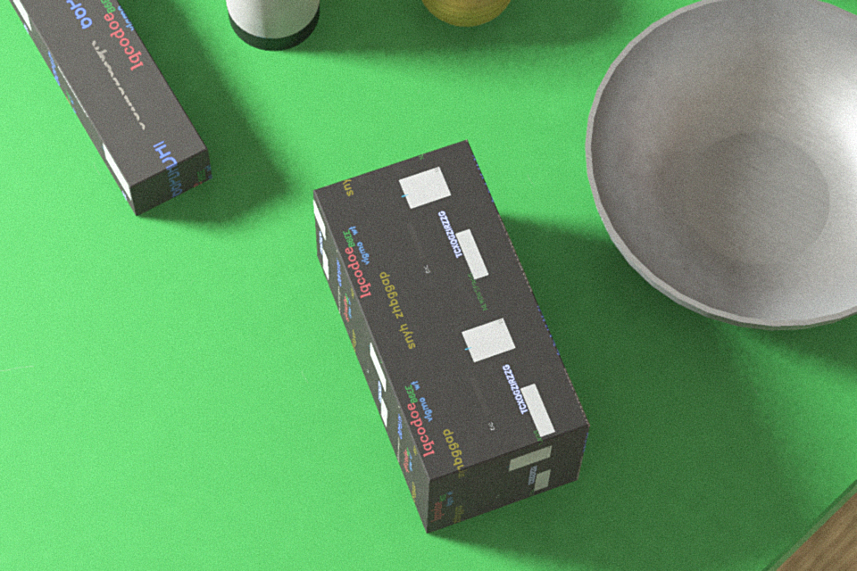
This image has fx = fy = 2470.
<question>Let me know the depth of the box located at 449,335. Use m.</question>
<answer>1.22 metres</answer>
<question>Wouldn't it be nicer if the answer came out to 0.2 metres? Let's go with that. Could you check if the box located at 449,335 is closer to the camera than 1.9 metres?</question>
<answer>yes</answer>
